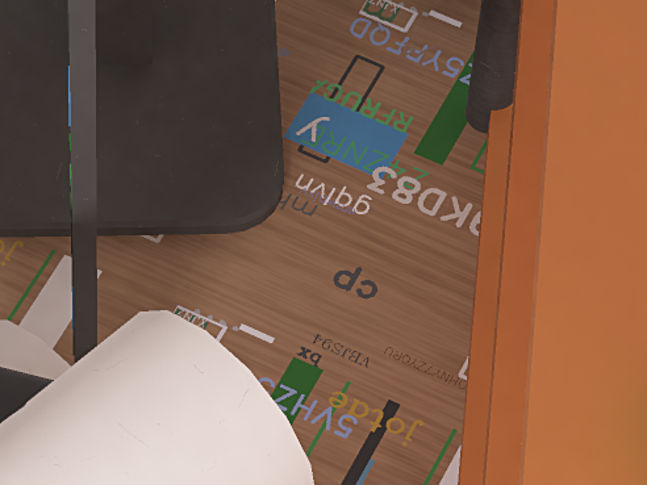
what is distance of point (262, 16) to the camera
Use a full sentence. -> The camera sees point (262, 16) at a depth of 145.9 centimeters.
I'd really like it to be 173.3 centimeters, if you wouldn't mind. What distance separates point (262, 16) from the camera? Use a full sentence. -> The depth at point (262, 16) is 145.9 centimeters.
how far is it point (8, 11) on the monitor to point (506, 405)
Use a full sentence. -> Taking depth into account, point (8, 11) on the monitor and point (506, 405) are 41.1 centimeters apart.
